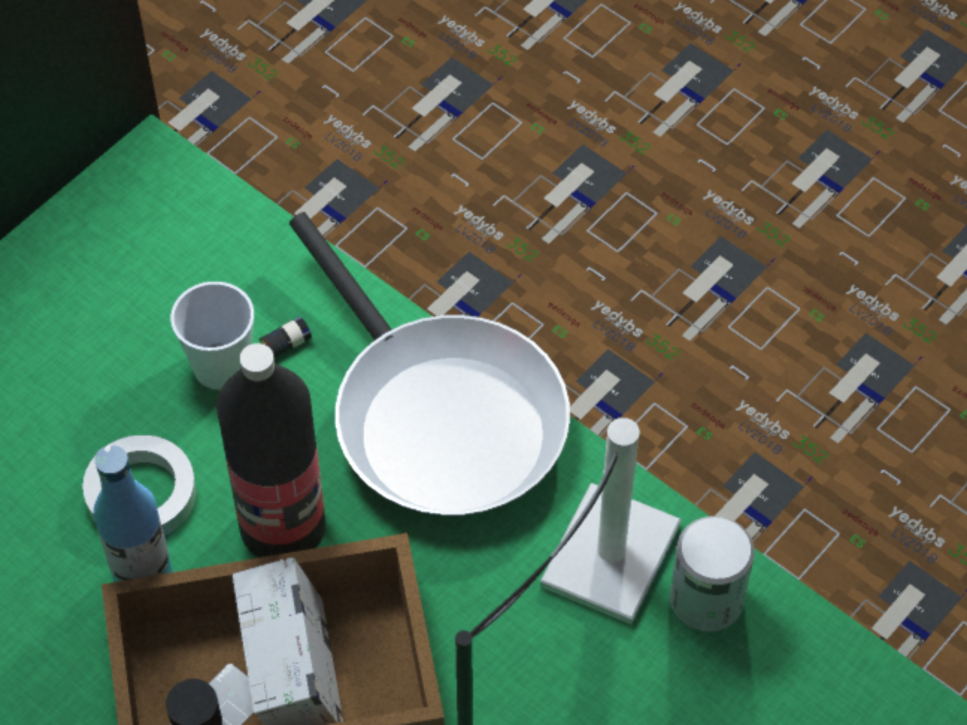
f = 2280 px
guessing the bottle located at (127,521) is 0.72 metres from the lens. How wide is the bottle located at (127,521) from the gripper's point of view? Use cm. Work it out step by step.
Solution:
Distance from the camera: about 215.2 cm
Edges: (94, 520), (155, 505)
Apparent size = sqrt((155 - 94)^2 + (520 - 505)^2) = 63 px
Physical size = distance from the camera * apparent size / focal length = 215.2 * 63 / 2280 = 5.9 cm
